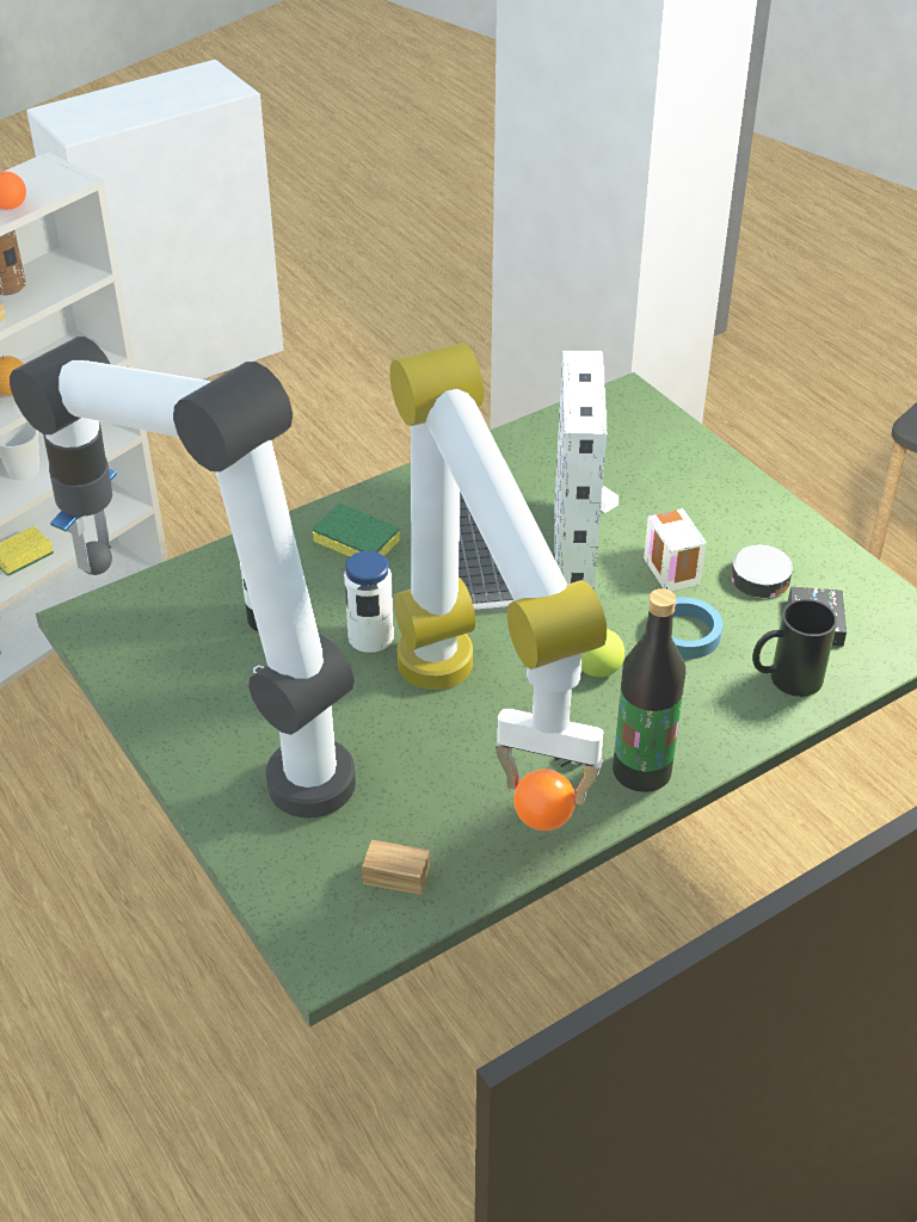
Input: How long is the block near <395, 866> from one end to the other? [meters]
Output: About 0.08 metres
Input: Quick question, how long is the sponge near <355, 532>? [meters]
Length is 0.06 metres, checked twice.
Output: 0.06 metres
